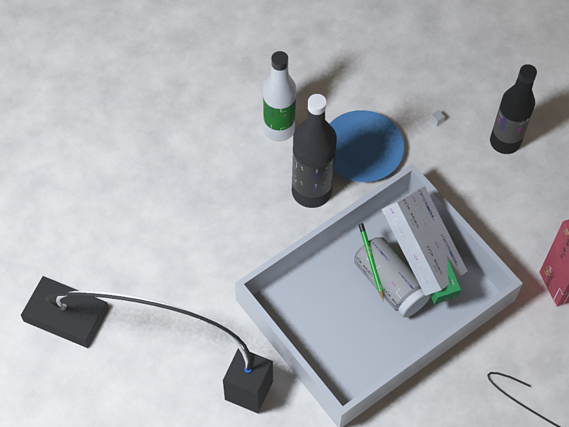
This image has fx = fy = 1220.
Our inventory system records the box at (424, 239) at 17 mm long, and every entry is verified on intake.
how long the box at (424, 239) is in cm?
I think there's been a mix-up: it looks like 17 cm, not 17 mm.

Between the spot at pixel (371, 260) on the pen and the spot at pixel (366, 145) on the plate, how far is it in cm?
About 28 cm

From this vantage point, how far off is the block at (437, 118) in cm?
About 233 cm

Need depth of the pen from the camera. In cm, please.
About 214 cm

